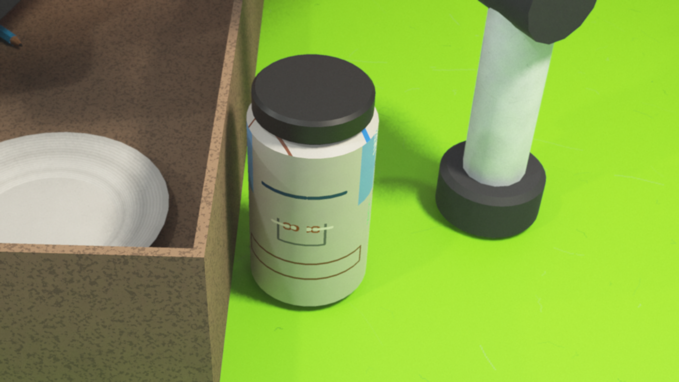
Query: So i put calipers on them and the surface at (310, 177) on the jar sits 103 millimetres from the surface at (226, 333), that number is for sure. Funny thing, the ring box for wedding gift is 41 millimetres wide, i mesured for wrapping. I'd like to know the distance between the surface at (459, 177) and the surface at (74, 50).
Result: About 302 millimetres.
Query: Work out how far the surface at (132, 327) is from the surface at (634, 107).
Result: About 399 millimetres.
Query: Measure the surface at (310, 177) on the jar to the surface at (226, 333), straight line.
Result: 103 millimetres.
